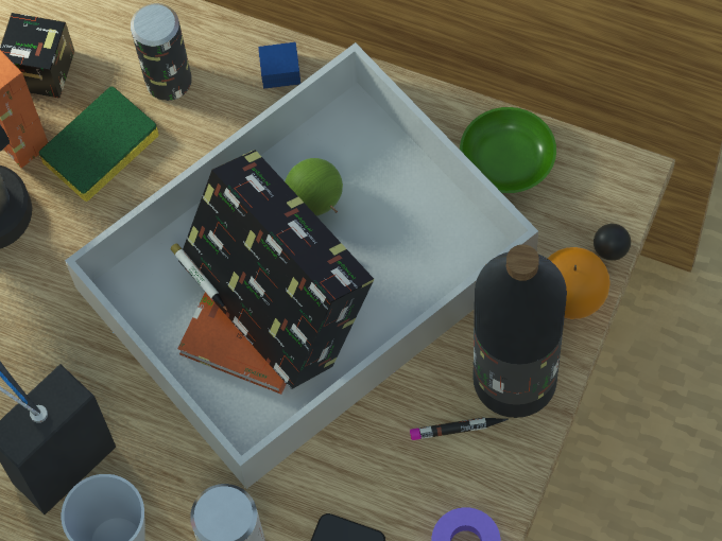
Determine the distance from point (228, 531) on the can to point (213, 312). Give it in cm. 30 centimeters
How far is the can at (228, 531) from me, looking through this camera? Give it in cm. 218 centimeters
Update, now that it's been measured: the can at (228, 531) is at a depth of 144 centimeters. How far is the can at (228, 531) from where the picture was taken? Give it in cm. 144 centimeters
